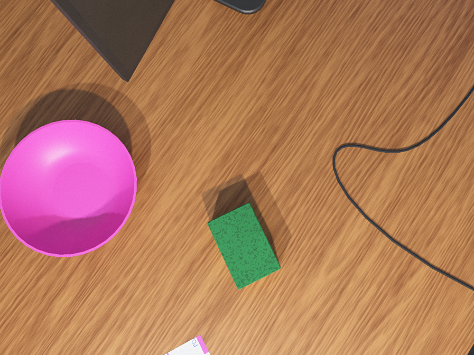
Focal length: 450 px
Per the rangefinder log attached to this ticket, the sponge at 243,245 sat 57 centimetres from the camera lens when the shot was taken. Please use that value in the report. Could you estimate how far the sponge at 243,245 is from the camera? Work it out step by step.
Depth = 57.0 cm, as given
Answer: 57.0 cm
